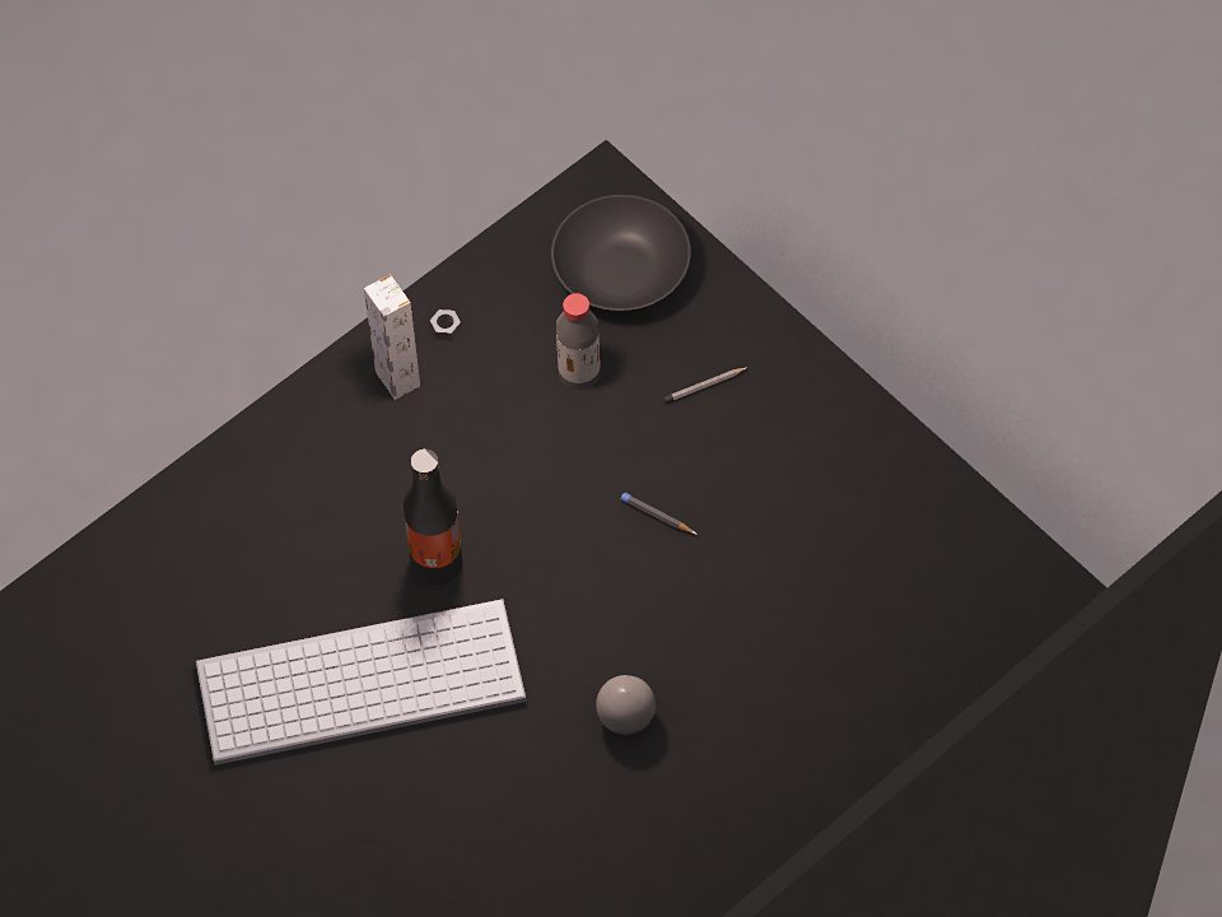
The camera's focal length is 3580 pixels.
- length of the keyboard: 0.36 m.
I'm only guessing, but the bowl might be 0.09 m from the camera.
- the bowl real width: 0.17 m.
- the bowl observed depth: 4.37 m.
